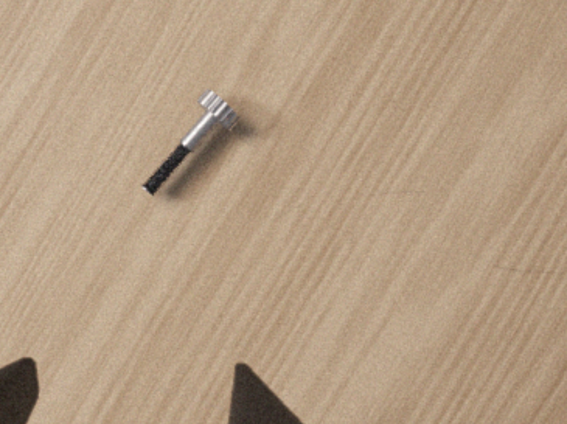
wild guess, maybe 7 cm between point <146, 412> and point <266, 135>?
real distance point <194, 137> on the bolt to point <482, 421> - 14 cm
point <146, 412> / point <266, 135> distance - 10 cm
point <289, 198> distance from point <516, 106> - 8 cm
